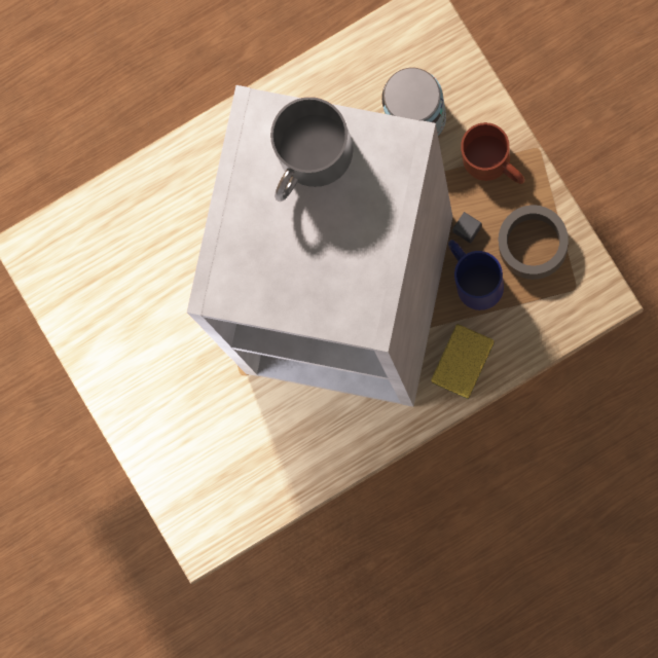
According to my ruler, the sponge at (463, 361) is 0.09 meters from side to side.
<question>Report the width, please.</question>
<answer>0.09 meters</answer>
